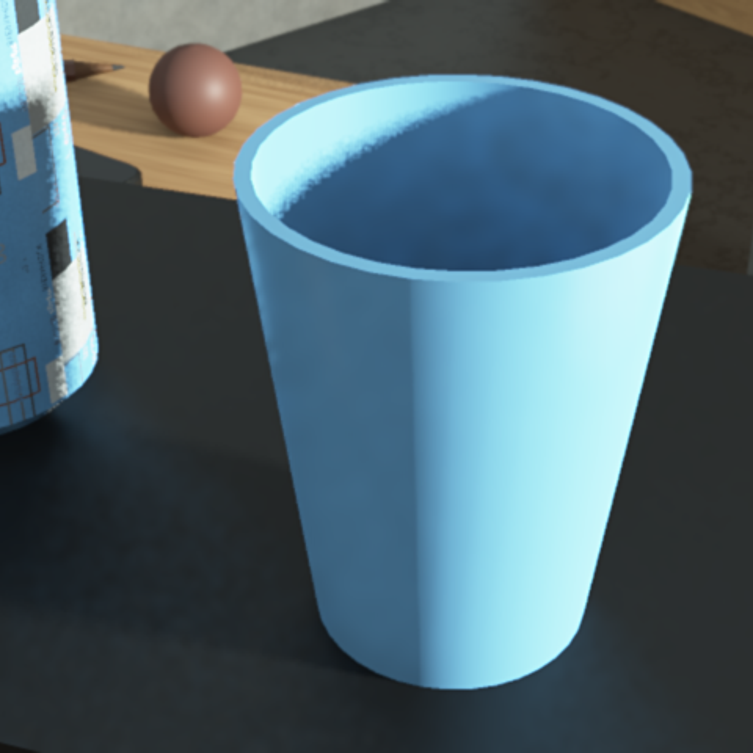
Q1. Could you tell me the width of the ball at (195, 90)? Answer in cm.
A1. 3.8 cm.

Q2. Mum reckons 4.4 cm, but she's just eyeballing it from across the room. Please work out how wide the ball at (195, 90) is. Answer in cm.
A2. 3.8 cm.

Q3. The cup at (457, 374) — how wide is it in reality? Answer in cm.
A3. 6.5 cm.

